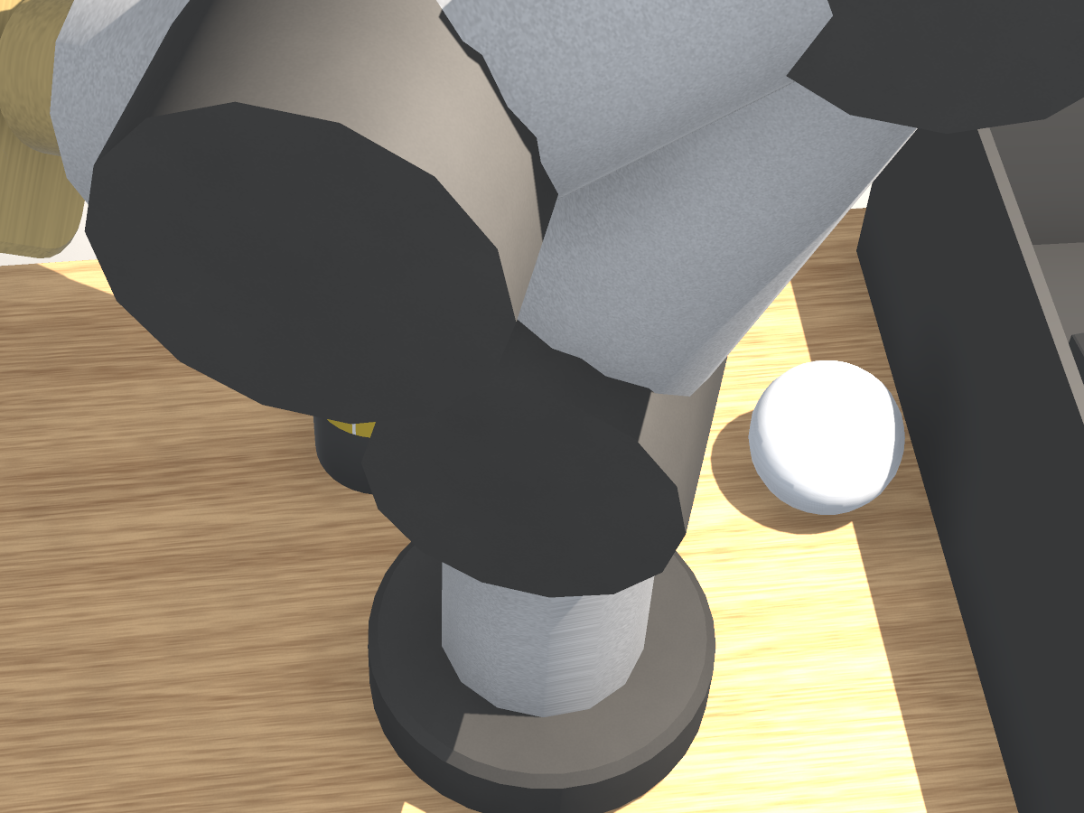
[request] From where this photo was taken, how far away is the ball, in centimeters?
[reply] 82.8 centimeters
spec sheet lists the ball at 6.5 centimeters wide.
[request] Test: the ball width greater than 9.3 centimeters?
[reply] no
